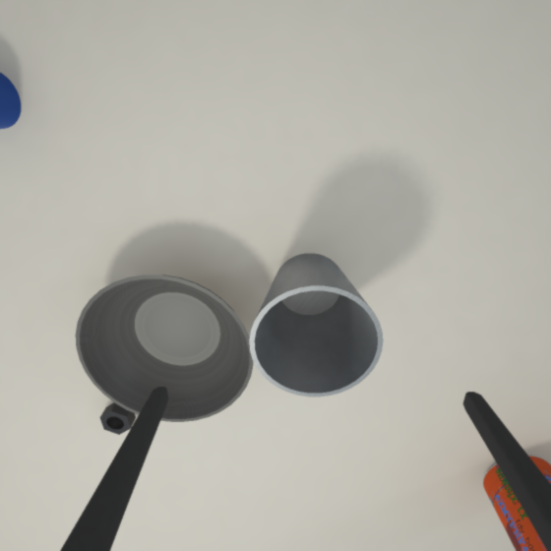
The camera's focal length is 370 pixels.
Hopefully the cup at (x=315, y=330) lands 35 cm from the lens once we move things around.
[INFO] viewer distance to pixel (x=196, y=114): 24.4 cm
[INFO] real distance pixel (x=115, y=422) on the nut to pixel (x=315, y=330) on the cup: 21.8 cm
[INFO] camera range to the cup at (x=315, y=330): 28.3 cm
